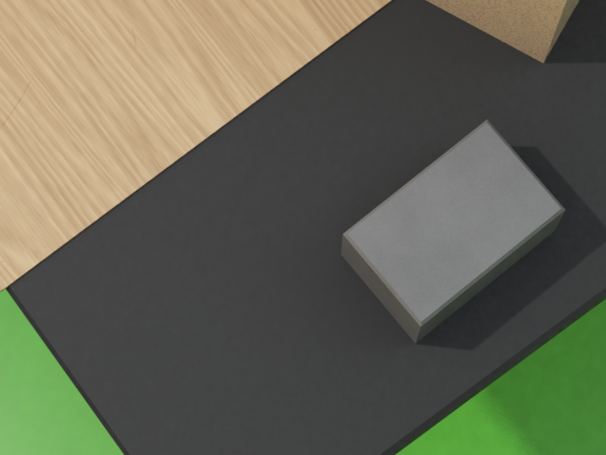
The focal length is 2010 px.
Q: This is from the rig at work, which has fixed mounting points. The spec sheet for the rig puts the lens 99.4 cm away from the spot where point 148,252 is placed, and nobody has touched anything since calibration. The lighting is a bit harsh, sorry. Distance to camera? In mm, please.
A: 994 mm.
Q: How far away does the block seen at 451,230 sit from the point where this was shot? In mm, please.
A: 948 mm.
